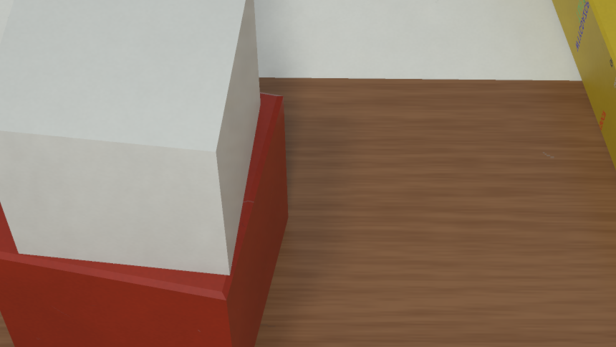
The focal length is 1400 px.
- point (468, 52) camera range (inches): 15
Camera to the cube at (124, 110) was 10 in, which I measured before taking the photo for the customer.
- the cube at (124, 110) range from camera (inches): 10
